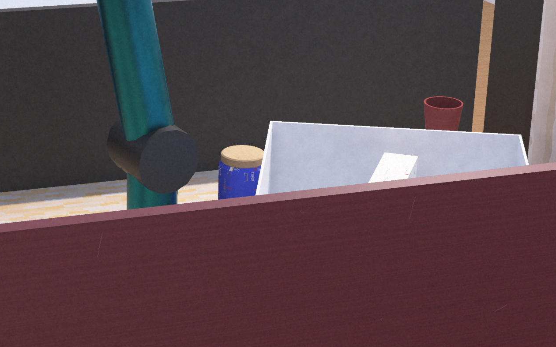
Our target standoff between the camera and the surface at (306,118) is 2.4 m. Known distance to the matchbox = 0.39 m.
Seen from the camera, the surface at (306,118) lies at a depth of 2.87 m.
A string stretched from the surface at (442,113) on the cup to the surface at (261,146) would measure 0.38 m.
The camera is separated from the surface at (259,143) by 2.85 m.
